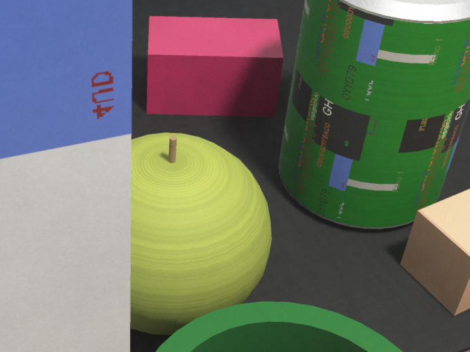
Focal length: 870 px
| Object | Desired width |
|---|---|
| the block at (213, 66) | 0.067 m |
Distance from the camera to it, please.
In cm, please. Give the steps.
Real size ≈ 6.5 cm
Endpoints: (147, 65), (282, 68)
Size in the image = √((282 − 147)² + (68 − 65)²) = 135 px
Distance = focal length × real size / size in the image = 870 × 6.5 / 135 = 41.9 cm
